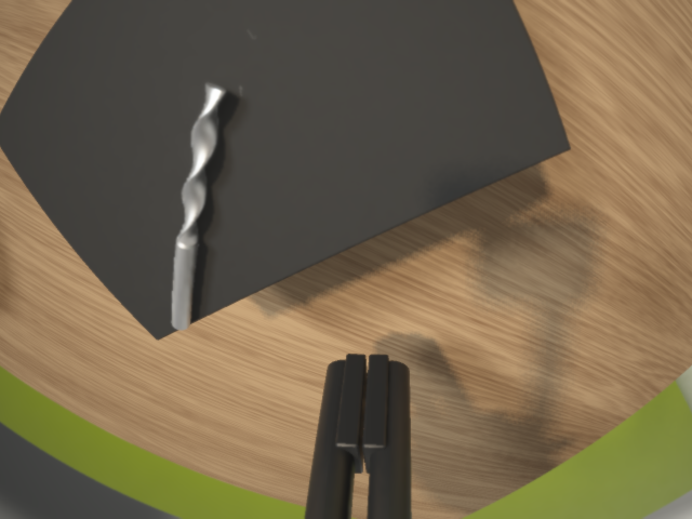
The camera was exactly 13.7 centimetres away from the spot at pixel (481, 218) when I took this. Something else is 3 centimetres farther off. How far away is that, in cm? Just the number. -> 16.7
